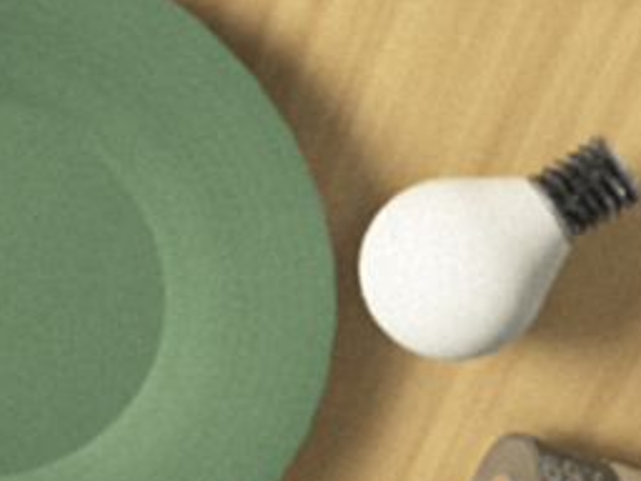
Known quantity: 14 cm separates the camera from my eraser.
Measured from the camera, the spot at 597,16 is 21.3 cm away.
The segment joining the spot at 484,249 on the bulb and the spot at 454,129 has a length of 3.7 cm.
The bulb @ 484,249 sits 19.3 cm from the camera.
